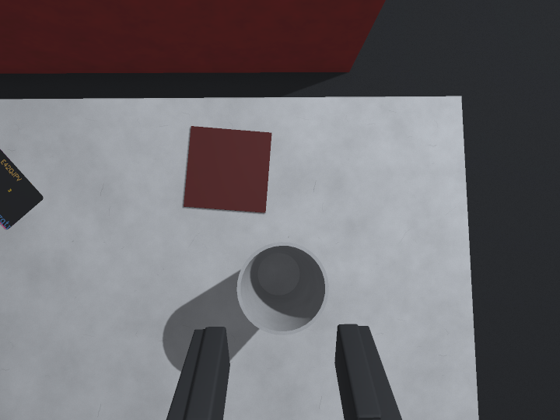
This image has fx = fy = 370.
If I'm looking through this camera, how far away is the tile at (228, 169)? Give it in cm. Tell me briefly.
About 42.4 cm.
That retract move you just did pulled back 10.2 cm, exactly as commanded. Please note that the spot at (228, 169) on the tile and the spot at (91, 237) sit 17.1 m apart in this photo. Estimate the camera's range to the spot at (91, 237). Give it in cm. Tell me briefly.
Approximately 41.6 cm.
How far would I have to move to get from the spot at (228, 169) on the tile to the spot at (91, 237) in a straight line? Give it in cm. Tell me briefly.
I think there's been a mix-up: it looks like 17.1 cm, not 17.1 m.
